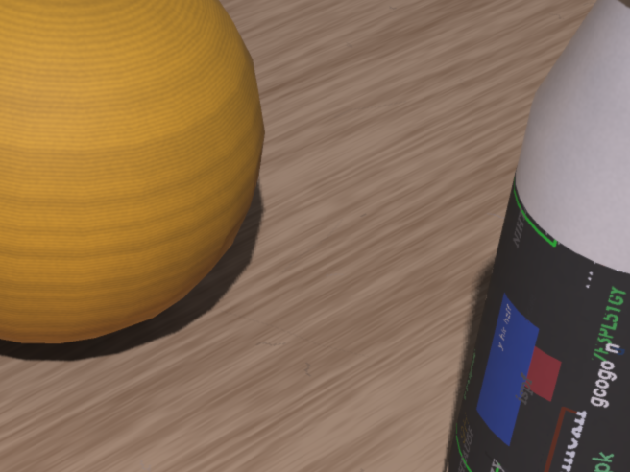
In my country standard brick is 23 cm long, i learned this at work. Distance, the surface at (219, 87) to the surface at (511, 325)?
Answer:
7 cm
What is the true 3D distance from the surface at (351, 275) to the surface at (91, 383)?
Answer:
7 cm
